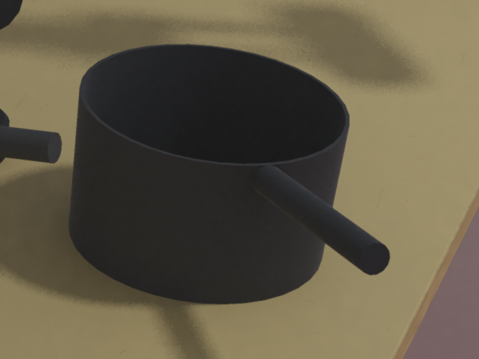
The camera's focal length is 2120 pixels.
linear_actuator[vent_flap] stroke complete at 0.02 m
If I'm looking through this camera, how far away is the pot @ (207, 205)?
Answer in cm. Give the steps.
Actual size ≈ 19.4 cm
Edges: (73, 164), (337, 184)
Size in pixels = √((337 − 73)² + (184 − 164)²) = 265 px
Distance = focal length × actual size ÷ size in pixels = 2120 × 19.4 ÷ 265 = 155.2 cm
